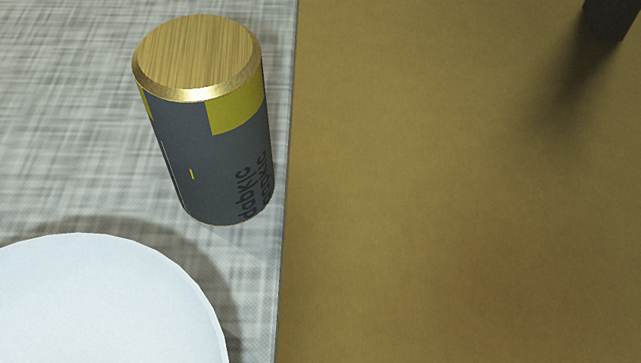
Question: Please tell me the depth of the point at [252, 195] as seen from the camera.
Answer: 0.33 m

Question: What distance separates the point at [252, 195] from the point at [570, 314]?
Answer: 1.05 m

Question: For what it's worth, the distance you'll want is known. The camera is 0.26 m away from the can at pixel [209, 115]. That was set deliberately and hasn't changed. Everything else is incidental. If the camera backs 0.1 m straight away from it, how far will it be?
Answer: 0.36 m

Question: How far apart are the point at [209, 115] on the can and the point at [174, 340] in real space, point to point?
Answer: 0.12 m

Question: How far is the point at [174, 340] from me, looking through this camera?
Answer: 0.28 m

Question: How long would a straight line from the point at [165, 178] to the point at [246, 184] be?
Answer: 0.08 m

